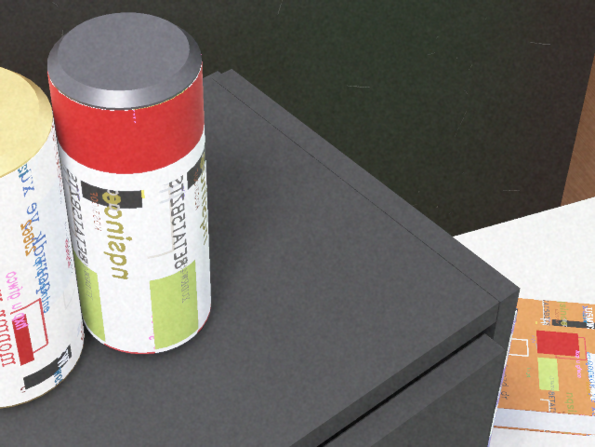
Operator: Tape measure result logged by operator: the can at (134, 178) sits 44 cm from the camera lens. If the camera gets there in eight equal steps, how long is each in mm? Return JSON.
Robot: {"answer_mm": 55}
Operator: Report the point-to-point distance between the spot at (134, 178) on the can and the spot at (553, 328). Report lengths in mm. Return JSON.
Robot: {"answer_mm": 712}
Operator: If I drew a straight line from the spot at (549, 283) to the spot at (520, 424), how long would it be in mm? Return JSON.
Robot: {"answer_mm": 171}
